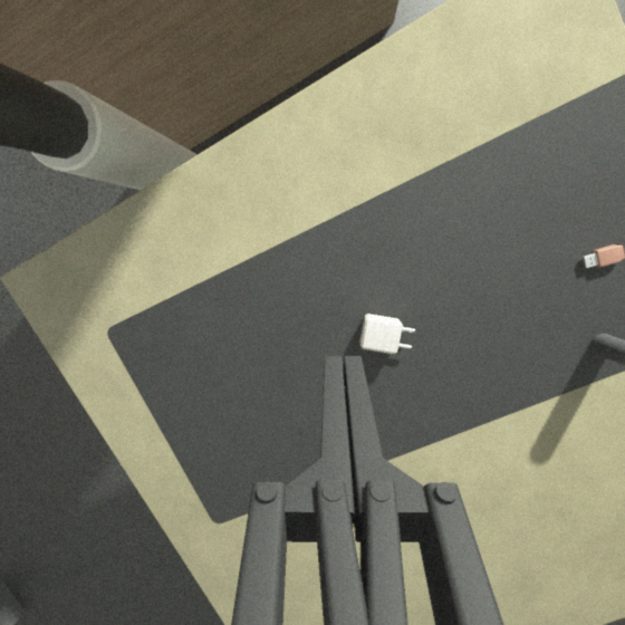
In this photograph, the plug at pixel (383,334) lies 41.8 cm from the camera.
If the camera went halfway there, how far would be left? 20.9 cm
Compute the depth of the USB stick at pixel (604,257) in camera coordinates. 40.1 cm
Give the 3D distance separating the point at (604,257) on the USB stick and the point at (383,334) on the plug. 23.9 cm
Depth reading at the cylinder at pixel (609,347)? 39.7 cm
